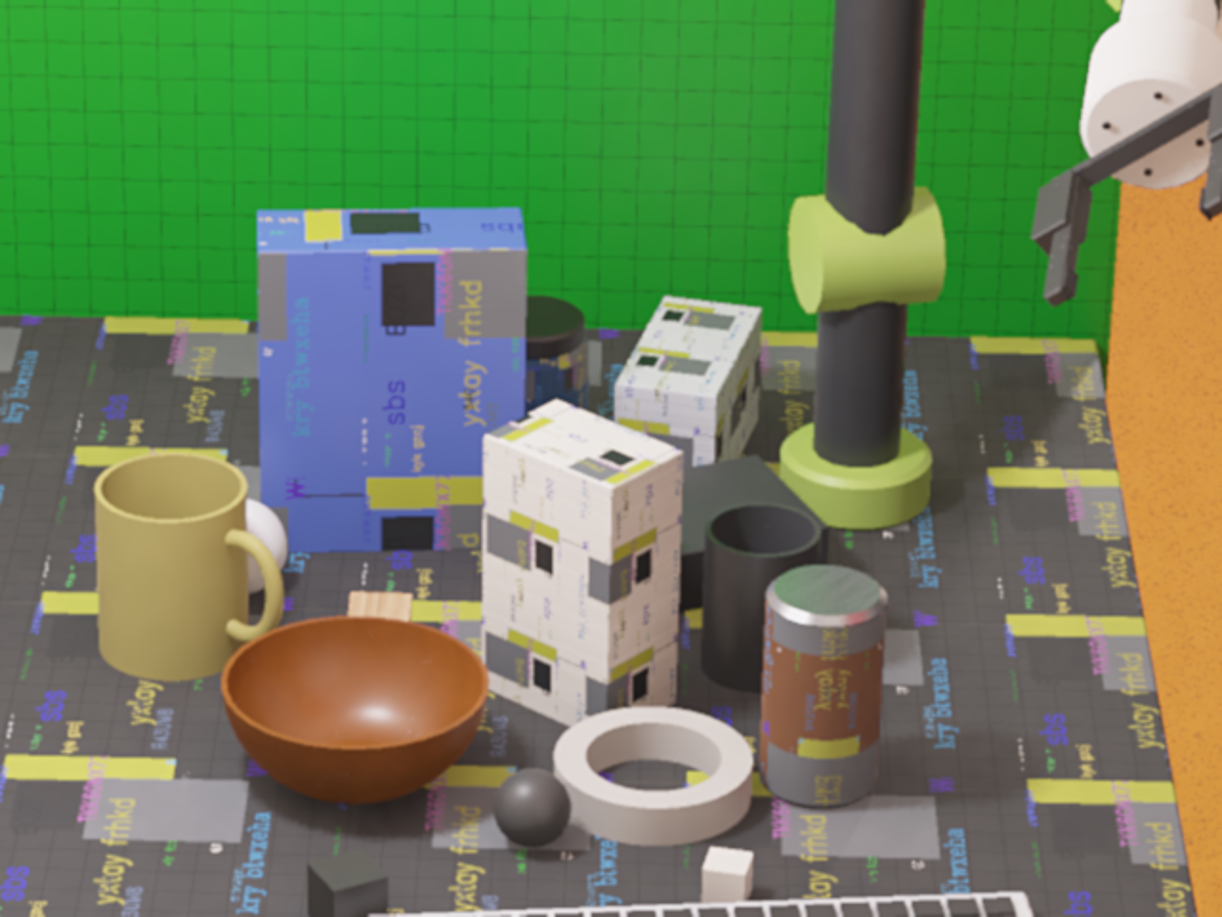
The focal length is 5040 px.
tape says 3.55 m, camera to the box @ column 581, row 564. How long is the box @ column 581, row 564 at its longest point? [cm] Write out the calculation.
Distance ≈ 355.0 cm (given)
Edges: (575, 725), (585, 413)
Apparent size = sqrt((585 - 575)^2 + (725 - 413)^2) = 312 px
Actual size = distance * apparent size / focal length = 355.0 * 312 / 5040 = 22.0 cm
